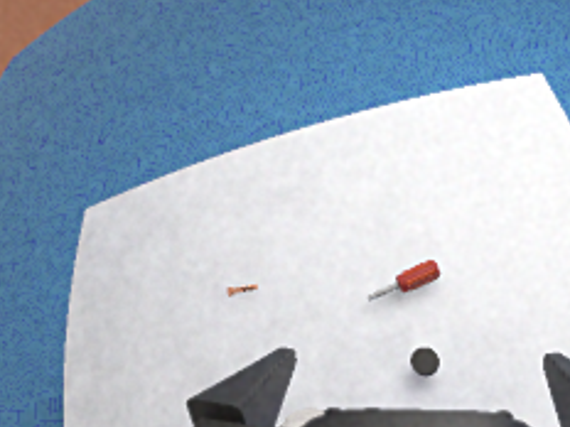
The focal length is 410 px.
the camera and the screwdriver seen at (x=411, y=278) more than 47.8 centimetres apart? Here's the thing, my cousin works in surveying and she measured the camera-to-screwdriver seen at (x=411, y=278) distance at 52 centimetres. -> yep
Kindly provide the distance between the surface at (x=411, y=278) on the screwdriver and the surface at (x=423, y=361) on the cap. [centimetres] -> 11.3
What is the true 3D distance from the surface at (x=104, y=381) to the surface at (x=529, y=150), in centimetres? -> 84.6
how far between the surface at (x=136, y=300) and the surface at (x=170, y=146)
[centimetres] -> 155.5
